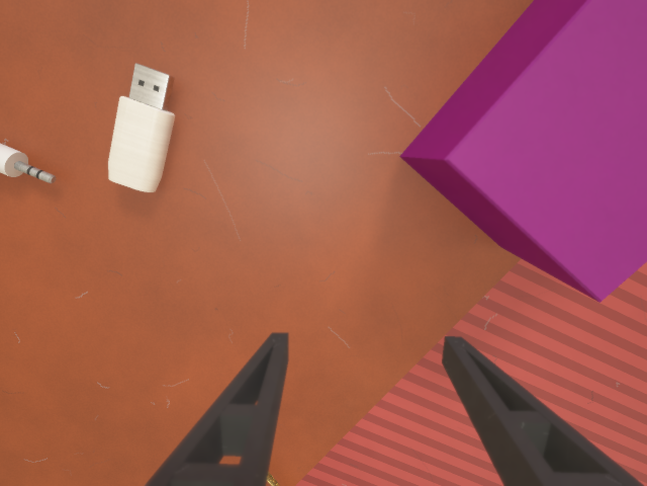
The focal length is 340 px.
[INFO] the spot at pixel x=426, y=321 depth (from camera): 148mm.
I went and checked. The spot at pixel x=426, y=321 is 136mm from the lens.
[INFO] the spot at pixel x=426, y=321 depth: 136mm.
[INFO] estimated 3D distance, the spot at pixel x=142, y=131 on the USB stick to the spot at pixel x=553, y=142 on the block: 114mm.
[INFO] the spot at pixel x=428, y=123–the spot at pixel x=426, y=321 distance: 75mm.
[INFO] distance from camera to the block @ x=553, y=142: 71mm.
